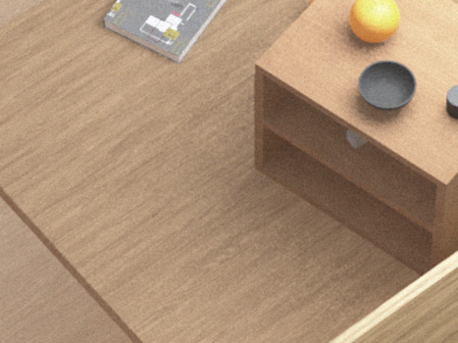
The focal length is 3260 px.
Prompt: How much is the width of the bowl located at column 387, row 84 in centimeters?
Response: The bowl located at column 387, row 84 measures 9 centimetres across.

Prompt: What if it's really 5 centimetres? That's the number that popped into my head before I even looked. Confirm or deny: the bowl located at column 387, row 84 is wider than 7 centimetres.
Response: Yes

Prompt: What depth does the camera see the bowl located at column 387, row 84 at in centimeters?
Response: Relative to the camera, the bowl located at column 387, row 84 sits at a depth of 481 centimetres.

